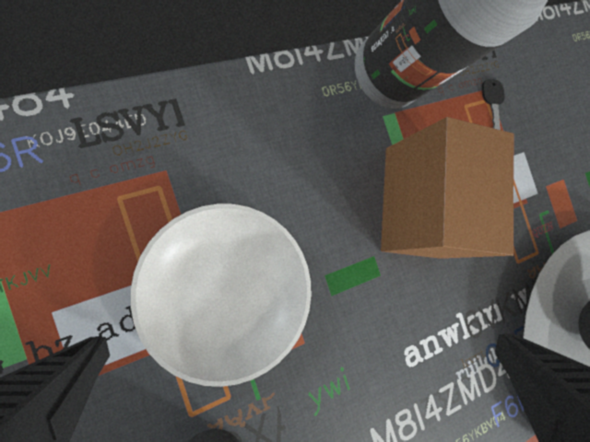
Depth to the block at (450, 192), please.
275 mm.

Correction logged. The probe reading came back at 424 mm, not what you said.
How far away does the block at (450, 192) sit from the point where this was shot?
424 mm.

